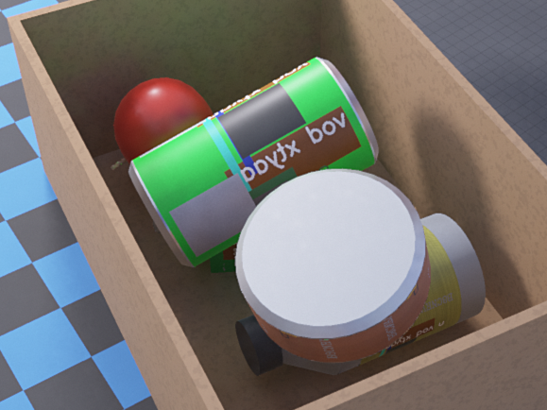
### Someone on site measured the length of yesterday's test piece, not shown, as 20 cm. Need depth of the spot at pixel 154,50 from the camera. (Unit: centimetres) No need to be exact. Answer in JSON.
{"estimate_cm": 64}

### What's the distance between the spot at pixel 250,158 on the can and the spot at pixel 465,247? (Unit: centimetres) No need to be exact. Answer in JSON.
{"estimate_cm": 12}

